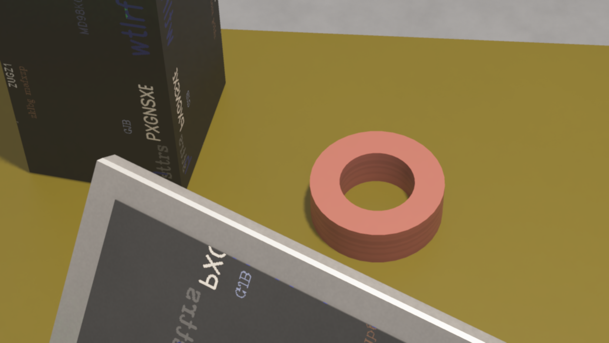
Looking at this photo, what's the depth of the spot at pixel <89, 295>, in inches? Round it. 16 inches
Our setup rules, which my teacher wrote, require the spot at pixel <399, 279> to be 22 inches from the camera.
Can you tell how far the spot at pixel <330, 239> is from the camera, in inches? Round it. 23 inches
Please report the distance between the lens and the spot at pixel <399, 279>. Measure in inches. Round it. 23 inches
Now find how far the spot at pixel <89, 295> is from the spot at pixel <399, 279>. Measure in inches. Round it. 8 inches
